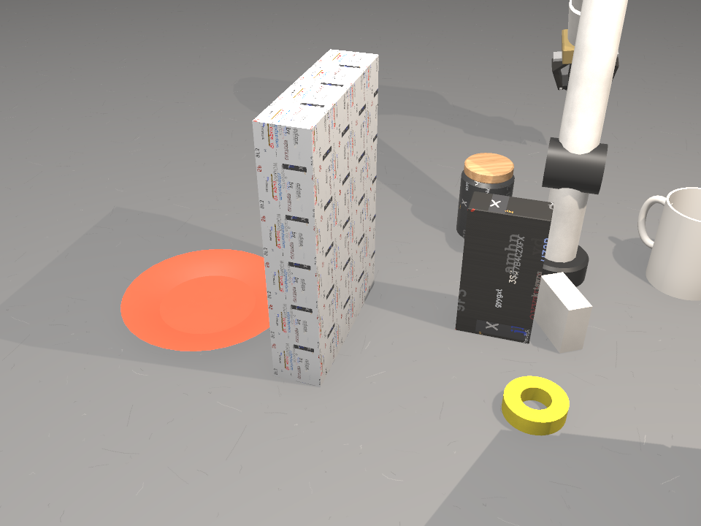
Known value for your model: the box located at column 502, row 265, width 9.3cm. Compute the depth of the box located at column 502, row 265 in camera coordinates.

Around 85.9cm

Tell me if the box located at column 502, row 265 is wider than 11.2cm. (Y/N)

N

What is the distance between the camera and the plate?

Around 97.8cm

